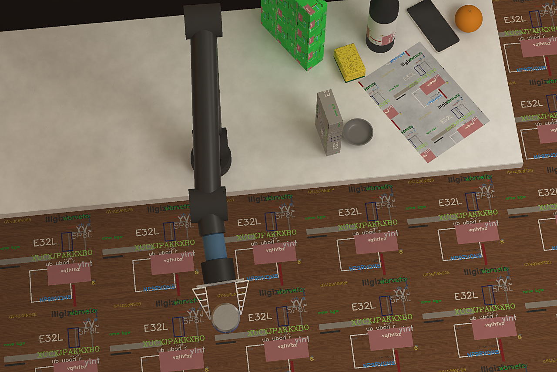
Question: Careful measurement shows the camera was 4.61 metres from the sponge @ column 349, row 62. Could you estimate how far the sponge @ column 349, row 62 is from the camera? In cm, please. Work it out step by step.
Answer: Distance ≈ 461.0 cm (as stated)
Answer: 461.0 cm
